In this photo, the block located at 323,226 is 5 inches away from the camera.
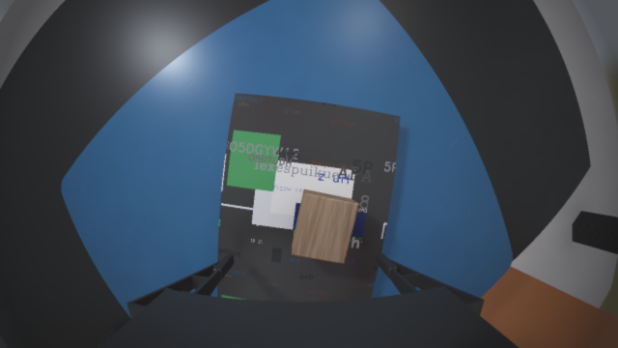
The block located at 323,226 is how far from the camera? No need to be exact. It's 5 inches away.
